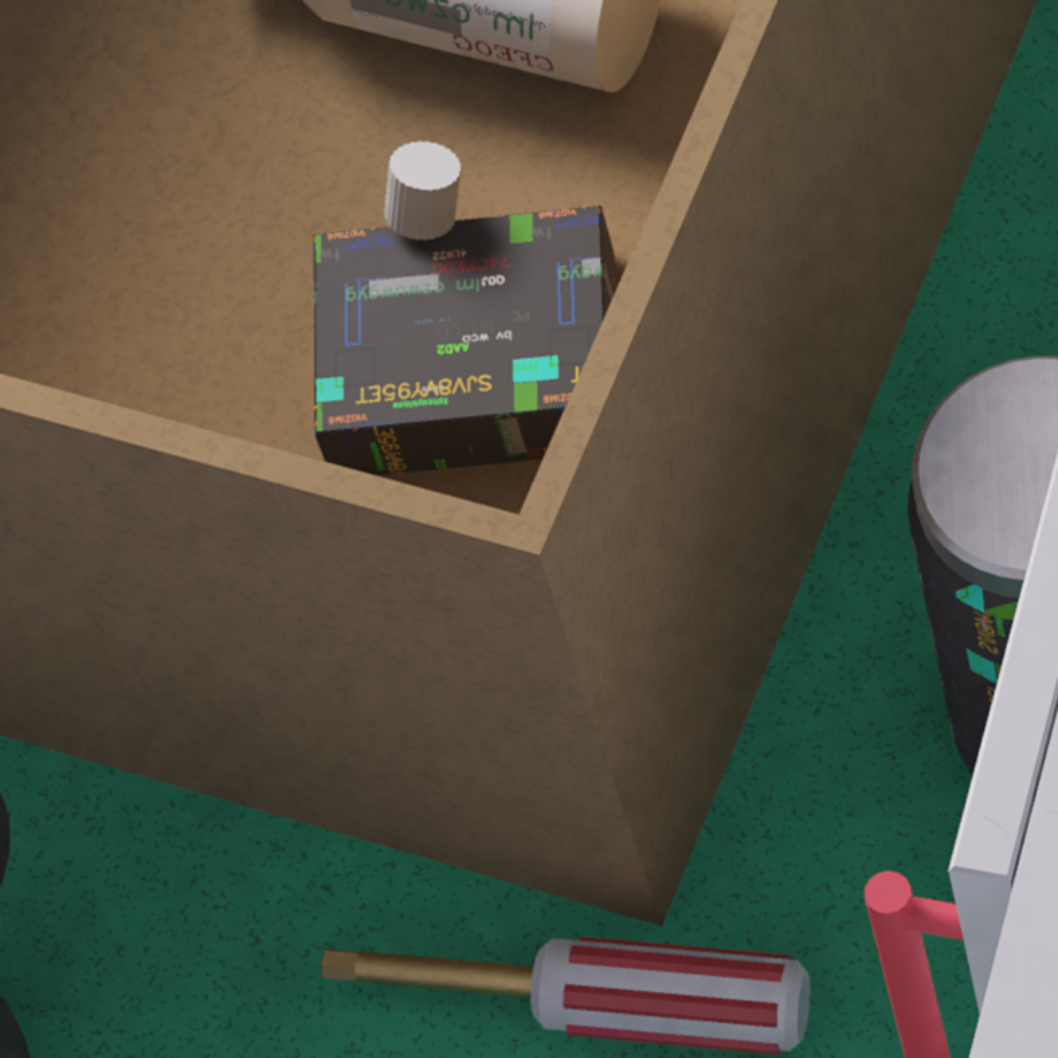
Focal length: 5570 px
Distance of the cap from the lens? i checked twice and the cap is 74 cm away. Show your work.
Distance ≈ 74.0 cm (given)
No estimate is needed, so the answer is 74.0 cm.
